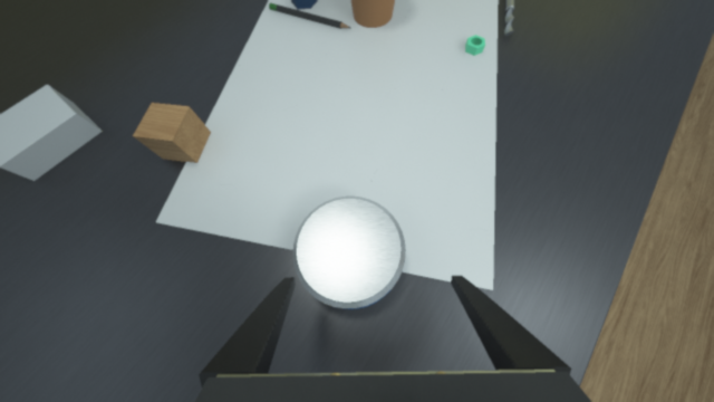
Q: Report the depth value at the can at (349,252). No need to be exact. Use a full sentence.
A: Measured from the camera, the can at (349,252) is 20 centimetres away.
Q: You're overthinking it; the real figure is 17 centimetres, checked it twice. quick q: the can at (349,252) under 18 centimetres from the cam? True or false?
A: True.
